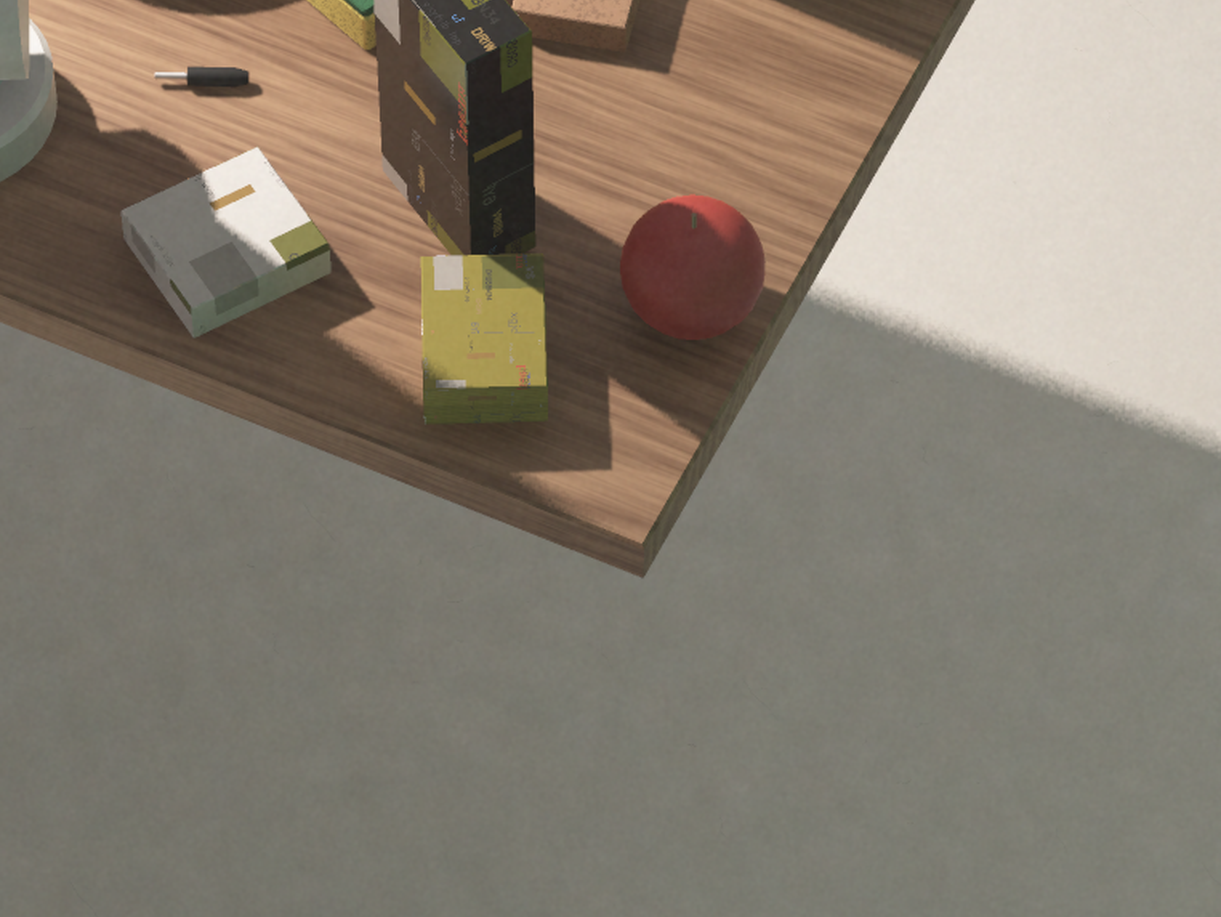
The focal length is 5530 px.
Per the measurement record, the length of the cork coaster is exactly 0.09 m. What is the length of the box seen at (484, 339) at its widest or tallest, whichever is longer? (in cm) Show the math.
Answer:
Depth ≈ 290.0 cm
Edges: (482, 254), (486, 423)
Apparent span = √((486 − 482)² + (423 − 254)²) = 169 px
Real span = depth × apparent span ÷ focal length = 290.0 × 169 ÷ 5530 = 8.9 cm
